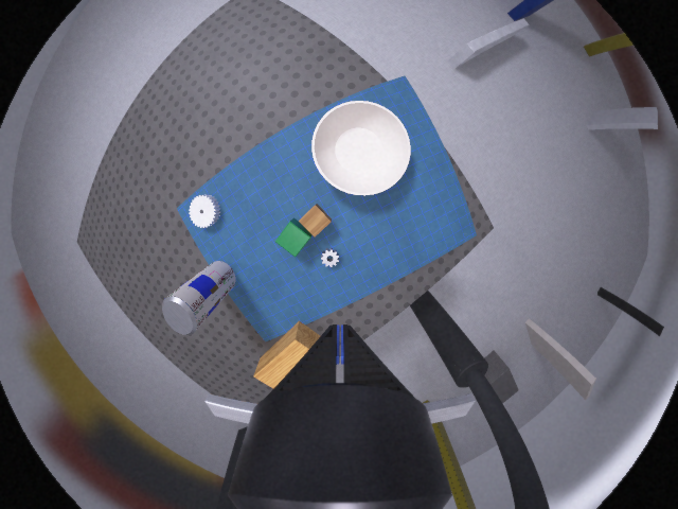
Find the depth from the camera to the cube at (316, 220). Approximately 283 mm.
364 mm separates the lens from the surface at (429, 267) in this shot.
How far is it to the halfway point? 182 mm.
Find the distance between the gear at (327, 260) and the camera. Approximately 340 mm.
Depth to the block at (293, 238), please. Approximately 302 mm.
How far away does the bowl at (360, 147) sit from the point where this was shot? Approximately 299 mm.
